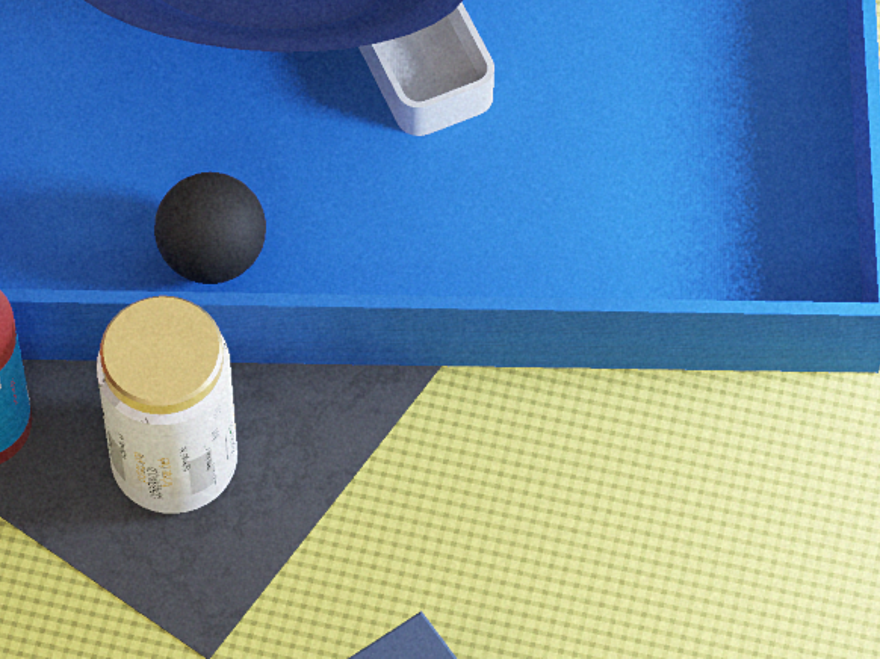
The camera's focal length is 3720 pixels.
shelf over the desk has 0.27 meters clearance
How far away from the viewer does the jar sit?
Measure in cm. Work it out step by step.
Actual size ≈ 7.1 cm
Edge pixels: (104, 410), (232, 398)
Size in the image = √((232 − 104)² + (410 − 398)²) = 129 px
Depth = focal length × actual size ÷ size in the image = 3720 × 7.1 ÷ 129 = 204.7 cm
